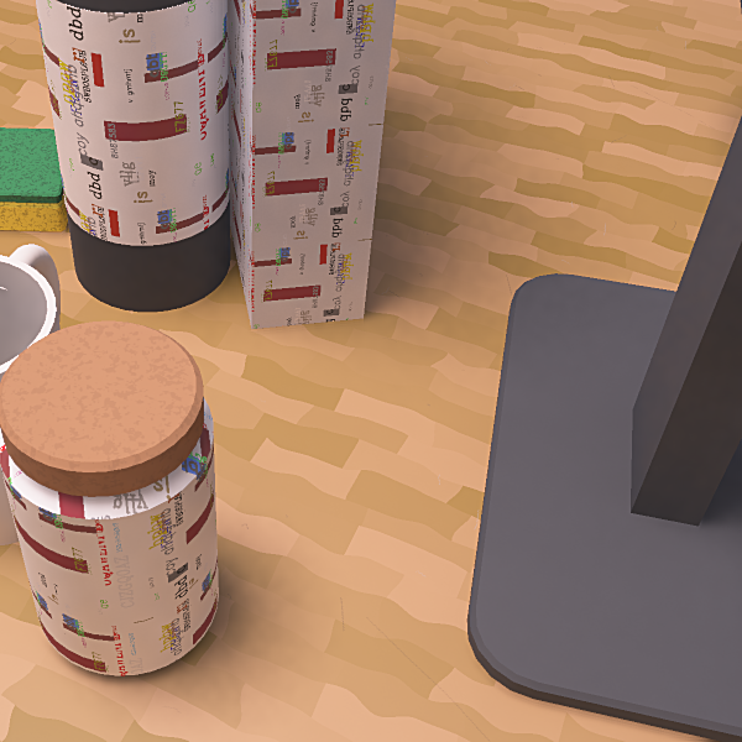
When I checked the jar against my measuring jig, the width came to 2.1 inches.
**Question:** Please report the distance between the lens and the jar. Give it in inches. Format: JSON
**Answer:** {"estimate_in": 10.5}

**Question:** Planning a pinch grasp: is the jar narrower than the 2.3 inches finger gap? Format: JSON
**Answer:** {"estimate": true}

